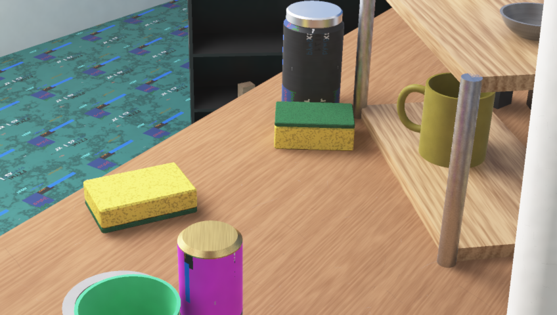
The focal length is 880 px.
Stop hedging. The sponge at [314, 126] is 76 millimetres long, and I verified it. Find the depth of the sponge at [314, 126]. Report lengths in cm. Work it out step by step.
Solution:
Physical size ≈ 7.6 cm (given)
Opposite edges: (274, 124), (354, 127)
Apparent size = √((354 − 274)² + (127 − 124)²) = 80 px
Distance from the camera = focal length × physical size / apparent size = 880 × 7.6 / 80 = 83.6 cm
